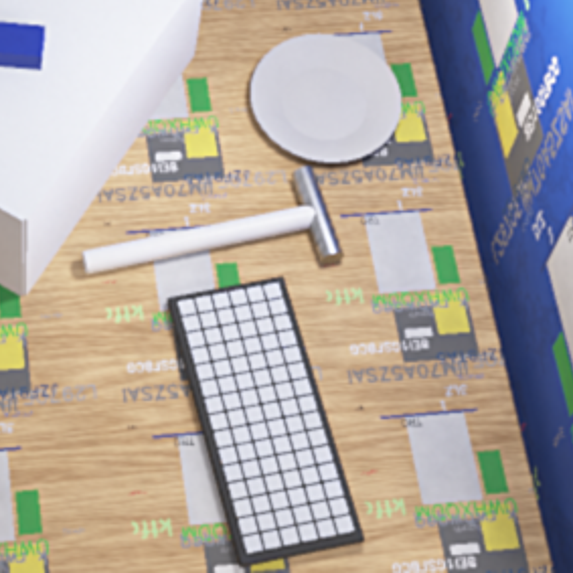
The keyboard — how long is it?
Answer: 0.3m
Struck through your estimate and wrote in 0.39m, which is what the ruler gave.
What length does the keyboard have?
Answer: 0.39m
